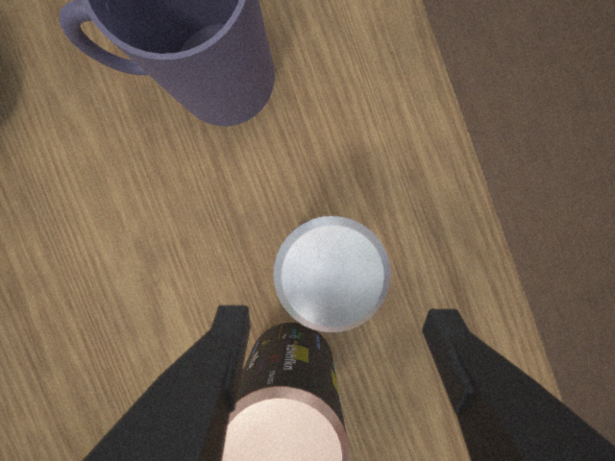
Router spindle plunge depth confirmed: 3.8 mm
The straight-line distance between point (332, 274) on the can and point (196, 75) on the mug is 136 mm.
